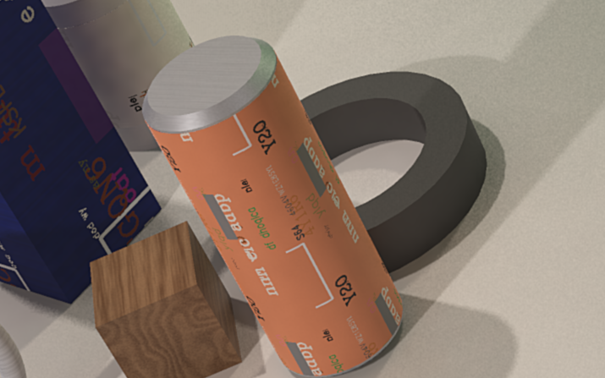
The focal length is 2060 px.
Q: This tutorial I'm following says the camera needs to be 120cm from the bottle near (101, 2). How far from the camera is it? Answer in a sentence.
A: It's about 92.9cm away.
